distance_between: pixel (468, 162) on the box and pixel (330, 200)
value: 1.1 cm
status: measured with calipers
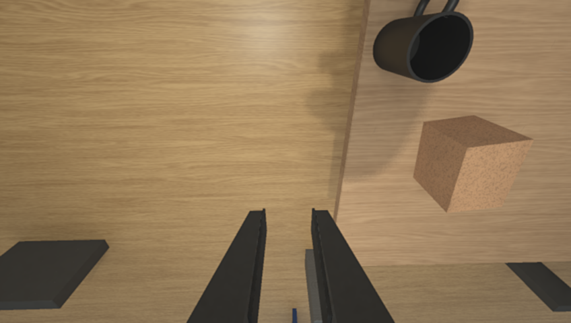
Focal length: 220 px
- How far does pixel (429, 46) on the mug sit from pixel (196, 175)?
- 1.24 m
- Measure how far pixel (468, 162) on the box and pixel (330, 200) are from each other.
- 1.1 cm can't be right. It looks like about 1.13 m.
